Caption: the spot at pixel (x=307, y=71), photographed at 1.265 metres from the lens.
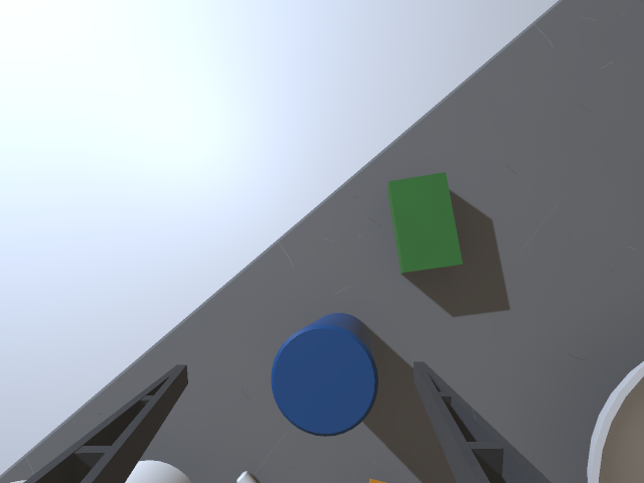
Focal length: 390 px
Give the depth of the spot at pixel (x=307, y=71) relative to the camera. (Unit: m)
1.265 metres
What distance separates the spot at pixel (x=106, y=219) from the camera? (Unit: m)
Around 1.282 metres
